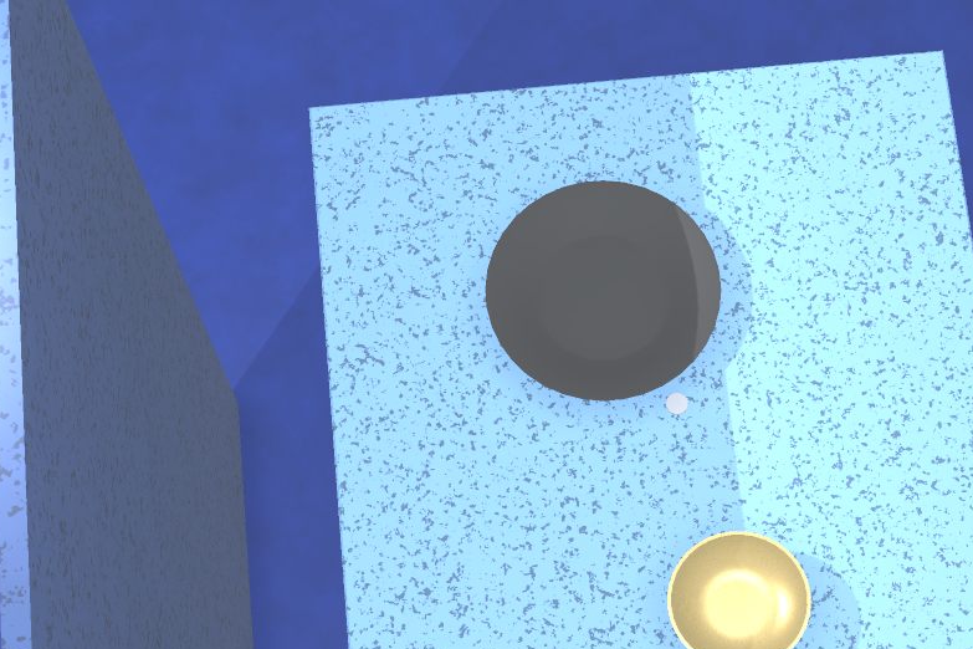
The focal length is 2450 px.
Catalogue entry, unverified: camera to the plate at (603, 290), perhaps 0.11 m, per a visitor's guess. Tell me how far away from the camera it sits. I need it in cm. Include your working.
True span ≈ 20.5 cm
Edge pixels: (486, 290), (720, 290)
Span in pixels = 720 - 486 = 234 px
Distance from the camera = focal length × true span / span in pixels = 2450 × 20.5 / 234 = 214.6 cm
